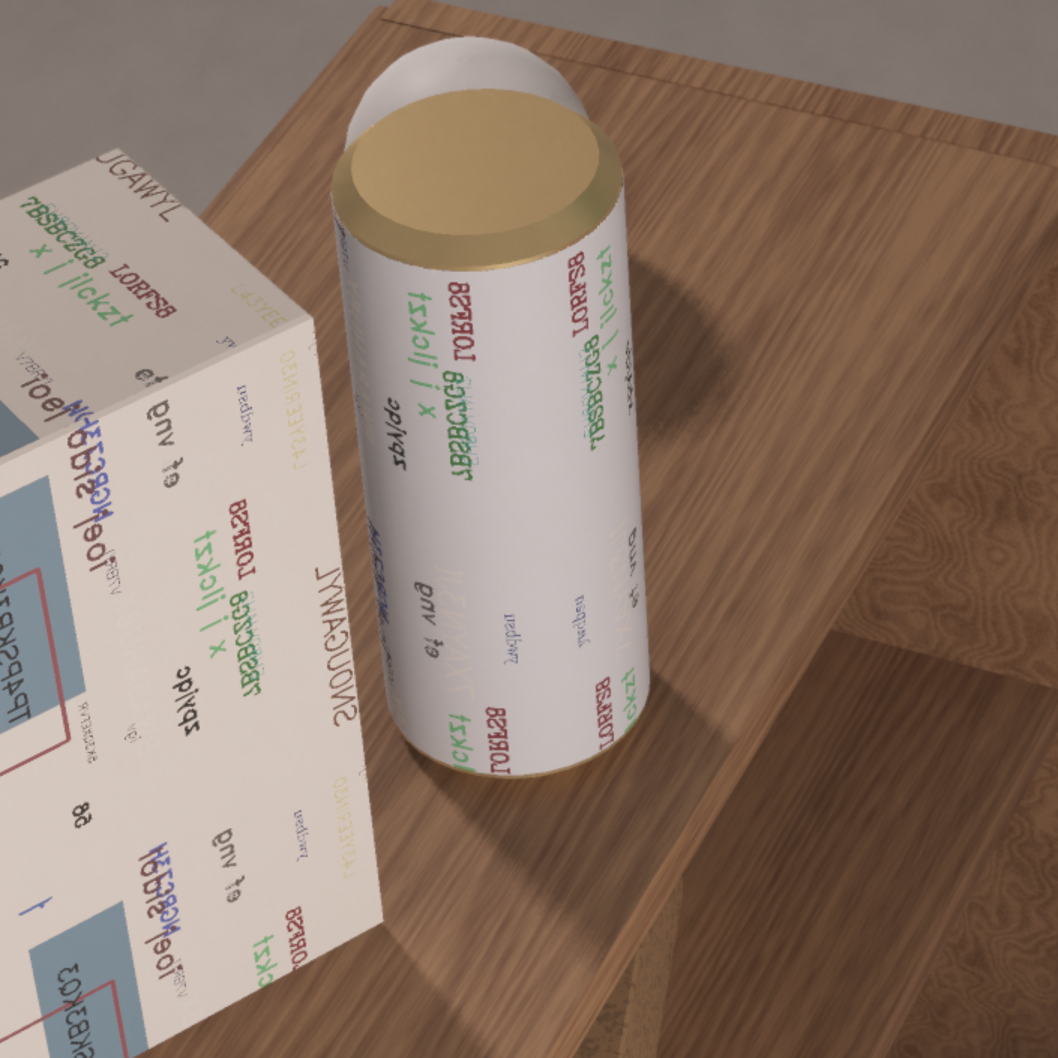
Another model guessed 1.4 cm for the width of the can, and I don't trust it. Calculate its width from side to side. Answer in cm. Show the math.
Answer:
Depth: about 78.7 cm
Endpoints: (359, 441), (635, 426)
Span in the image = sqrt((635 - 359)^2 + (441 - 426)^2) = 276 px
Focal length: about 4210 px
True span = depth * span in the image / focal length = 78.7 * 276 / 4210 = 5.2 cm
